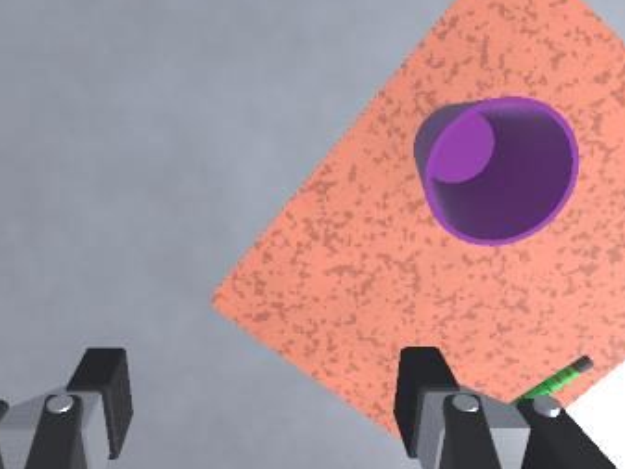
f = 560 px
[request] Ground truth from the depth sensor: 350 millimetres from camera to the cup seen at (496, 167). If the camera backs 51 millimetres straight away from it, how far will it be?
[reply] 401 millimetres
